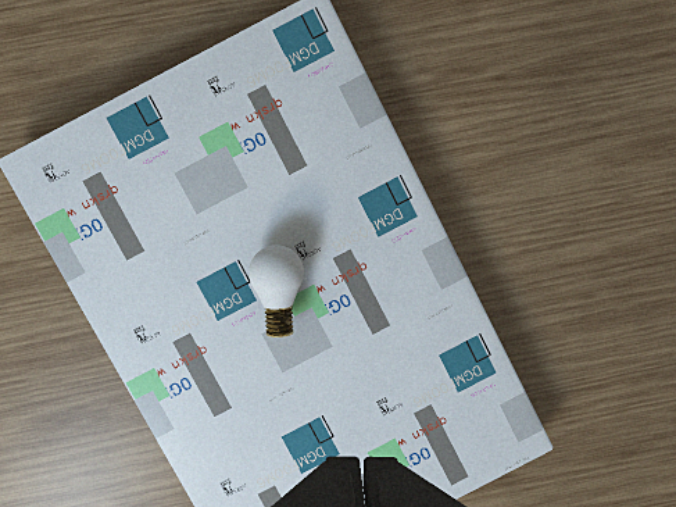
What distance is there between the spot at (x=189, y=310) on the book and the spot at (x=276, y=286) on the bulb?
46 millimetres
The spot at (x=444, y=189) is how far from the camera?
279 millimetres
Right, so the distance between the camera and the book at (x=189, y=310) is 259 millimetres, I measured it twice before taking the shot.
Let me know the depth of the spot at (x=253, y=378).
265 millimetres
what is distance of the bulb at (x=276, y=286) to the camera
239 millimetres
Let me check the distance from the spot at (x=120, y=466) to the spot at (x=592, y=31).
295 millimetres
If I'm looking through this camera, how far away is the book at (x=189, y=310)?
259 millimetres
